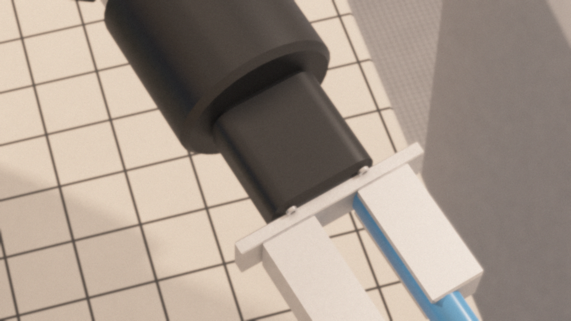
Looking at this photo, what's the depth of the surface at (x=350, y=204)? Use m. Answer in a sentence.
The depth is 0.623 m.
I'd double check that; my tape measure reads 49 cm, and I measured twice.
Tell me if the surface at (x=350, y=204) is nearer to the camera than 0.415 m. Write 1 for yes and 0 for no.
0
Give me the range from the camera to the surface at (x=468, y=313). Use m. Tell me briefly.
0.466 m from the camera.
